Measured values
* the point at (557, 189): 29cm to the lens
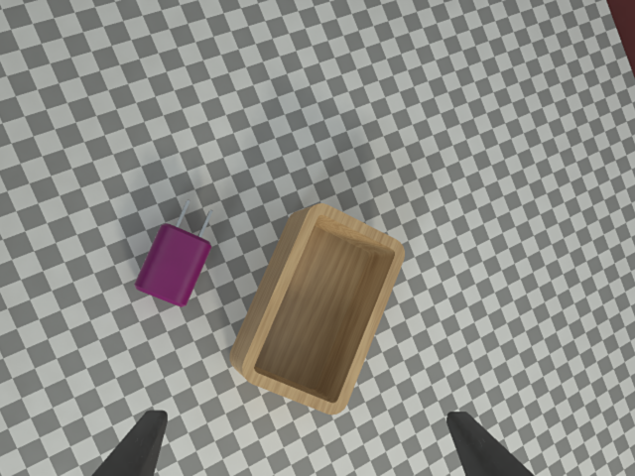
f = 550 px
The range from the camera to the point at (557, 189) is 29cm.
